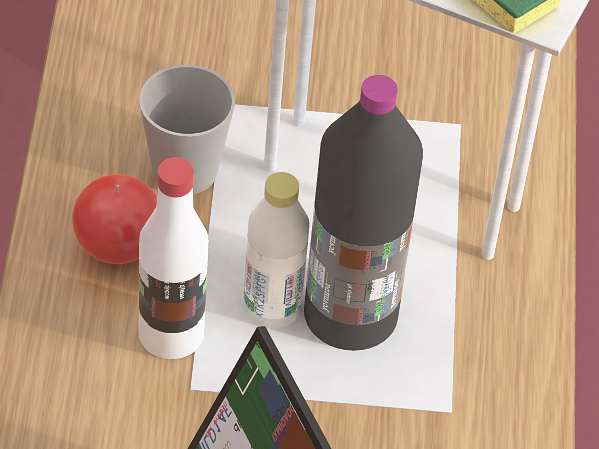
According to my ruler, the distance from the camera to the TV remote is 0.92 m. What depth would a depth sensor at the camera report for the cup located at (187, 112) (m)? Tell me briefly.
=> The cup located at (187, 112) has a depth from the camera of 2.28 m.
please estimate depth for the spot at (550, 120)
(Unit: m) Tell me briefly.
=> Measured from the camera, the spot at (550, 120) is 2.36 m away.
